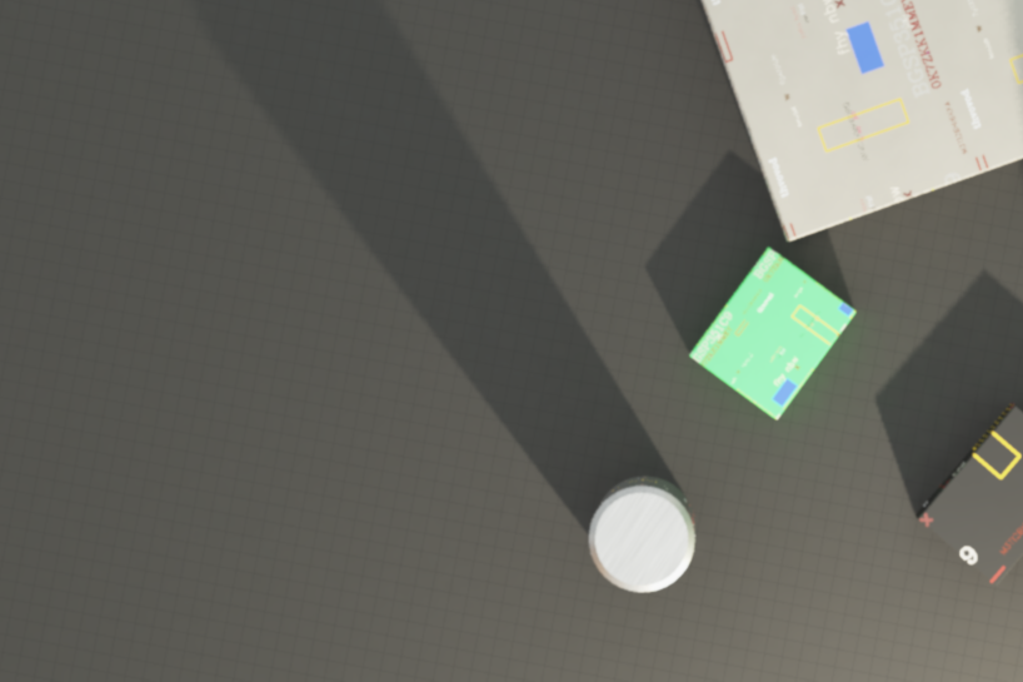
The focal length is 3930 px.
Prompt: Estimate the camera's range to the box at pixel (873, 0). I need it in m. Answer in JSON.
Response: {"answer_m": 2.52}

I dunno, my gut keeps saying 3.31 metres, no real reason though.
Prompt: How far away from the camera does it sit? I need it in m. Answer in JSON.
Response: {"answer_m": 2.52}

